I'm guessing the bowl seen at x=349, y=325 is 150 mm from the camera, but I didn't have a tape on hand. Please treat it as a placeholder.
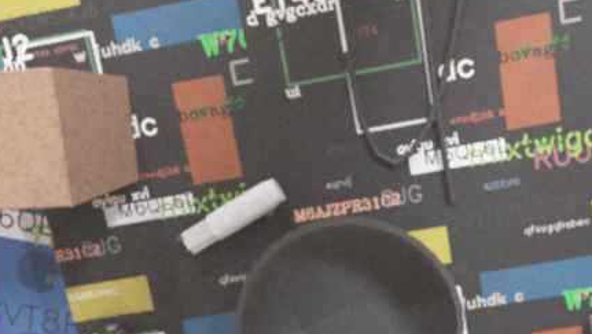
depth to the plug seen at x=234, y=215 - 244 mm
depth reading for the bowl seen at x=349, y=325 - 256 mm
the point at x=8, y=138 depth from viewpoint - 189 mm
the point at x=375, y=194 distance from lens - 251 mm
